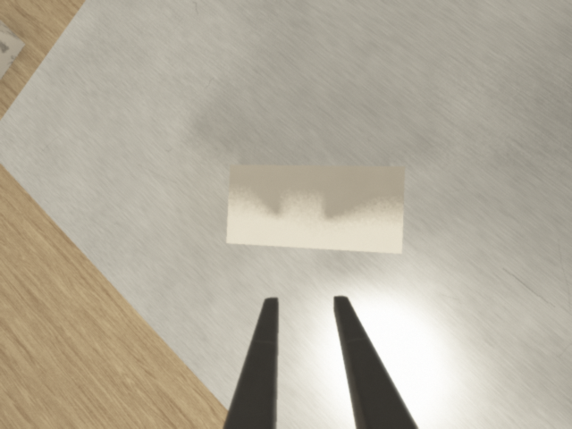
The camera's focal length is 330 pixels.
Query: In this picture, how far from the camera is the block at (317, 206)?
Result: 6.9 inches.
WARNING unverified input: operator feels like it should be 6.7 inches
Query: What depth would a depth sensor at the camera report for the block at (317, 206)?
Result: 6.9 inches.
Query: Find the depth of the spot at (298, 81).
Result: 9.2 inches.
